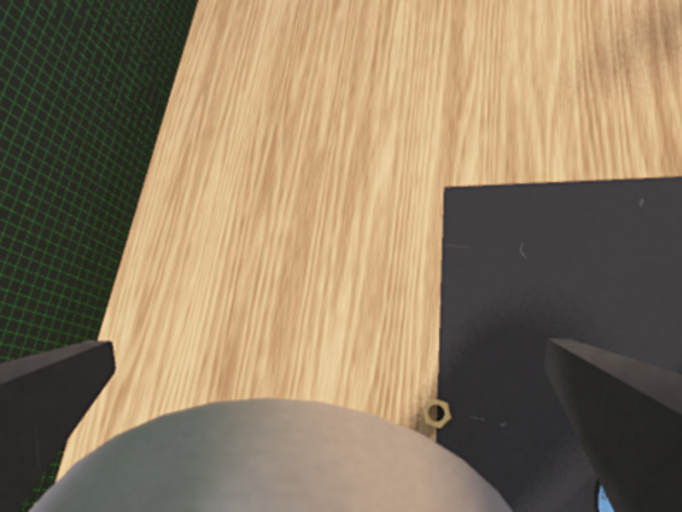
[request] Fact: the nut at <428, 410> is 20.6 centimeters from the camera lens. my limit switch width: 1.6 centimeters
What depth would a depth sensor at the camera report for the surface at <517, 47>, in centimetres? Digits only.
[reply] 26.1
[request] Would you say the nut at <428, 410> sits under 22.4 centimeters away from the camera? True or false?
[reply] True.
